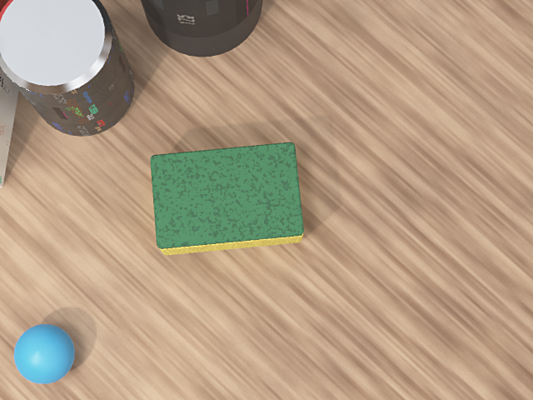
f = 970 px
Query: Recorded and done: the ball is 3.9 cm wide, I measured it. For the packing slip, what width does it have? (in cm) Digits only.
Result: 3.9
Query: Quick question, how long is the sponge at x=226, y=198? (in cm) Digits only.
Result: 9.9
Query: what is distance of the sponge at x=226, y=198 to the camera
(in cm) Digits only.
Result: 65.5
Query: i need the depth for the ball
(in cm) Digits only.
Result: 63.4
